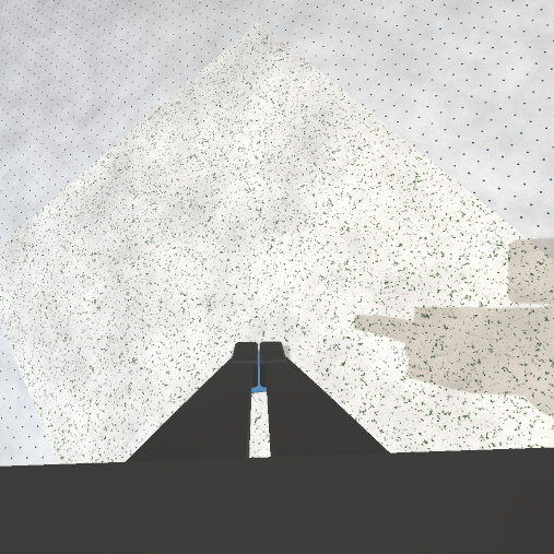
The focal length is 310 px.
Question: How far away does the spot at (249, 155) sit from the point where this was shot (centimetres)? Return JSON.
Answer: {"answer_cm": 31.2}

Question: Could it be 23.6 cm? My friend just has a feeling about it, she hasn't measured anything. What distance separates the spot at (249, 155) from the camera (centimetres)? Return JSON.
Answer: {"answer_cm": 31.2}

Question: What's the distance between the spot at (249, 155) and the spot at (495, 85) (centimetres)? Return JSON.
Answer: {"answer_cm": 22.9}

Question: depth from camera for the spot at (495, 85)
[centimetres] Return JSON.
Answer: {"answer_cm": 27.6}

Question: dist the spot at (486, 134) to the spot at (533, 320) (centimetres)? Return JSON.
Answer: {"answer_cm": 15.9}

